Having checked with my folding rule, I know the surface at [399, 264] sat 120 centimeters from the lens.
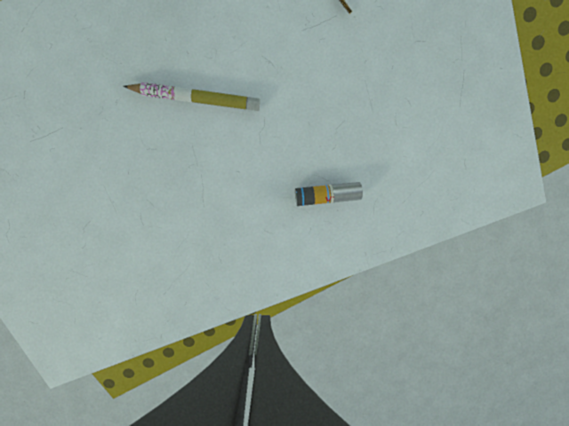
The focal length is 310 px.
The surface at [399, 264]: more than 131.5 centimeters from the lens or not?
Nope
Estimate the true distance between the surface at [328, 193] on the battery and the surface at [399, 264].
The Euclidean distance from the surface at [328, 193] on the battery to the surface at [399, 264] measures 105.4 centimeters.
